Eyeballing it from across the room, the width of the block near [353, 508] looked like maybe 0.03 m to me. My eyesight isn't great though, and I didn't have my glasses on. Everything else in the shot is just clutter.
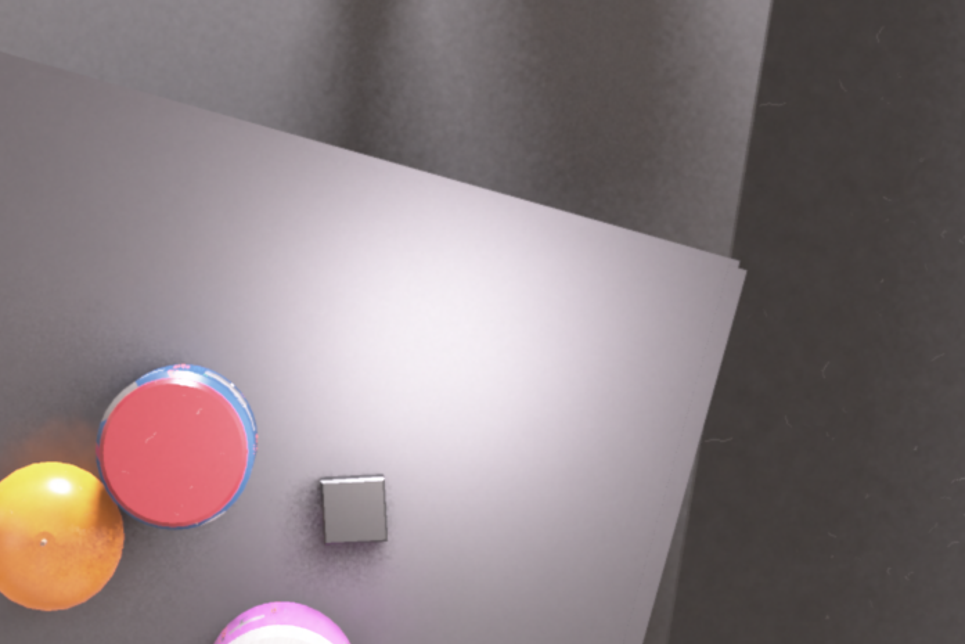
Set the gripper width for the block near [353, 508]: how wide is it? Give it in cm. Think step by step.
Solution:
Distance from the camera ≈ 153.4 cm
Opposite edges: (323, 510), (385, 507)
Apparent span = √((385 − 323)² + (510 − 507)²) = 62 px
Focal length ≈ 3220 px
True span = distance from the camera × apparent span / focal length = 153.4 × 62 / 3220 = 3.0 cm
